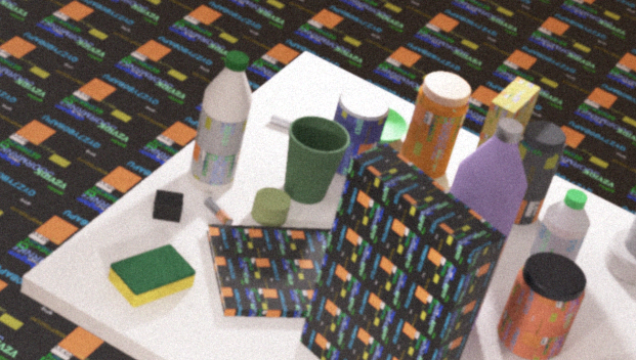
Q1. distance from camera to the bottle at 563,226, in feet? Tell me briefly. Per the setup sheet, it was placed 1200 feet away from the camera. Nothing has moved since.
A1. Roughly 7 feet. The 1200 feet figure must have the wrong number or unit.

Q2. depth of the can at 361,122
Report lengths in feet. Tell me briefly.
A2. Maybe 7.2 feet.

